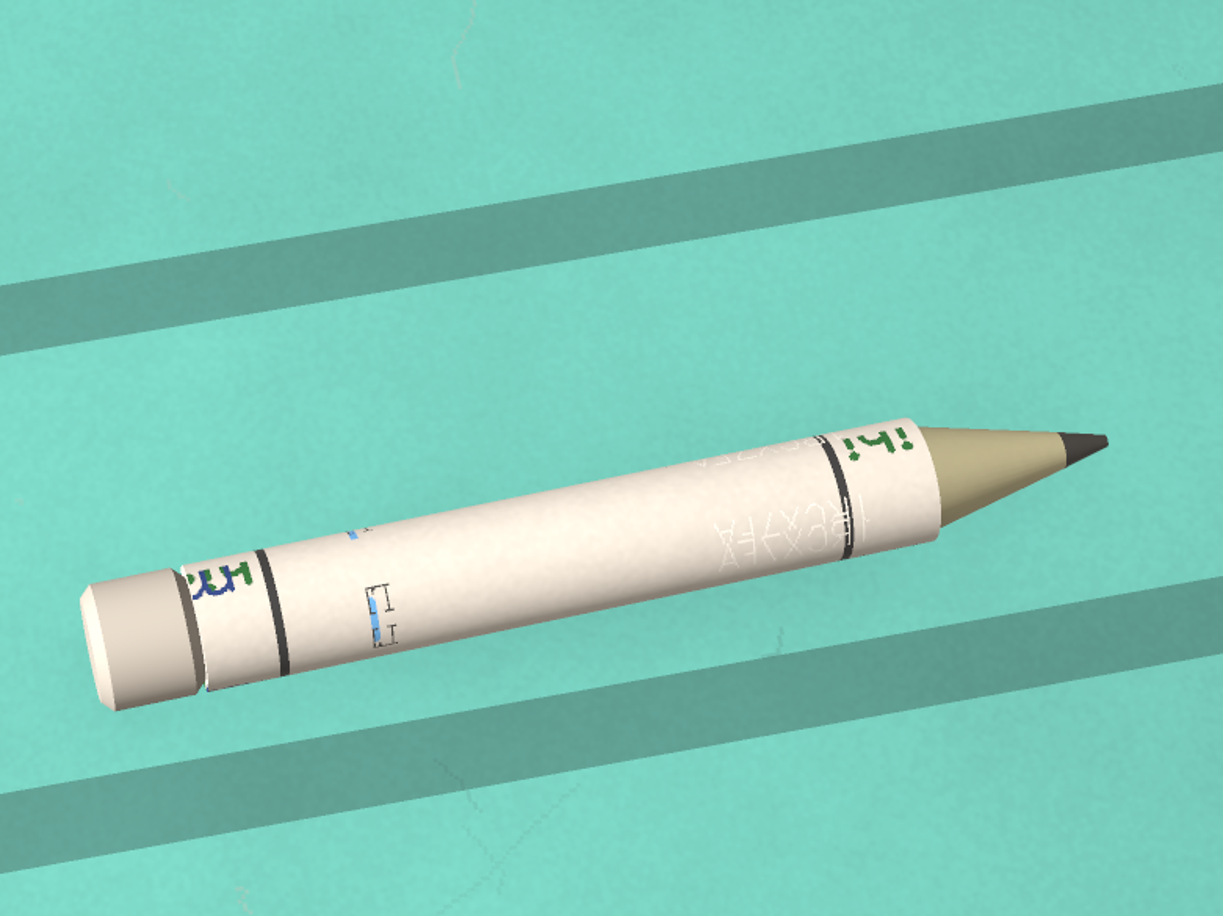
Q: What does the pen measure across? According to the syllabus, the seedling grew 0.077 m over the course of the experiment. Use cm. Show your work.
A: Distance from the camera: about 29.4 cm
Edges: (585, 483), (610, 606)
Apparent size = sqrt((610 - 585)^2 + (606 - 483)^2) = 126 px
Focal length: about 3470 px
True size = distance from the camera * apparent size / focal length = 29.4 * 126 / 3470 = 1.1 cm
